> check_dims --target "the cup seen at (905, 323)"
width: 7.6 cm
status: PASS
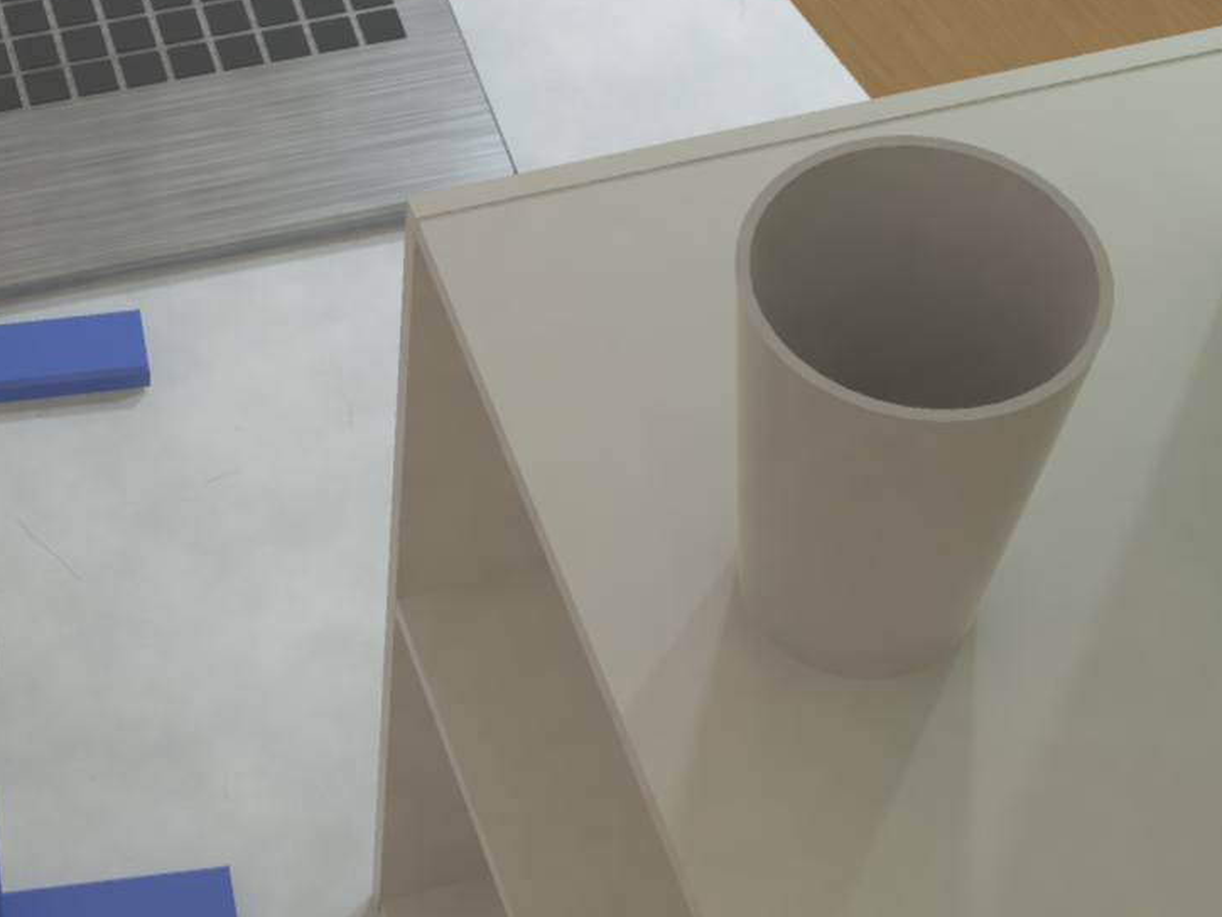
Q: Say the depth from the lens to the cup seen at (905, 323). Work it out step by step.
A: Actual size = 7.6 cm (from the question)
Opposite edges: (736, 332), (1040, 474)
Size in the image = √((1040 − 736)² + (474 − 332)²) = 336 px
Focal length ≈ 3740 px
Depth = focal length × actual size / size in the image = 3740 × 7.6 / 336 = 84.6 cm
